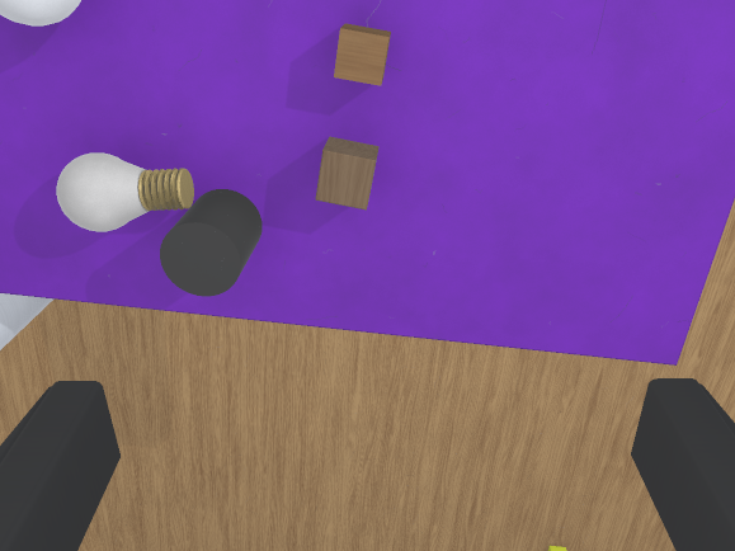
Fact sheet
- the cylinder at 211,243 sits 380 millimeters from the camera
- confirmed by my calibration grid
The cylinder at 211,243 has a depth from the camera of 380 millimeters.
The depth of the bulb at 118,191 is 389 millimeters.
